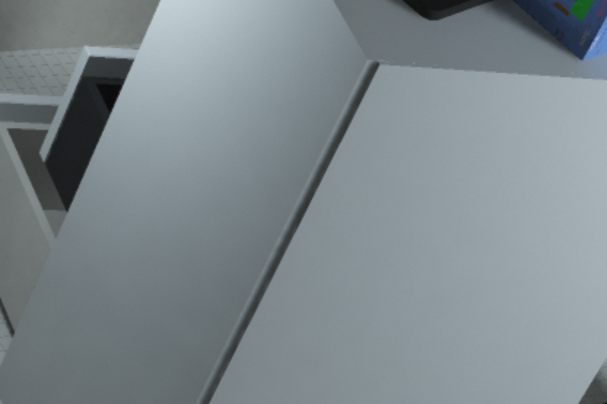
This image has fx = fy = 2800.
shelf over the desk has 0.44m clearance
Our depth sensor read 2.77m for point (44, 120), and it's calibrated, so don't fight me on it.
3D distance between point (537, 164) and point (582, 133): 0.04m.
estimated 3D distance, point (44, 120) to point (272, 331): 0.57m.
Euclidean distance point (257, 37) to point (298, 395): 0.32m.
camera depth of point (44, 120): 2.77m.
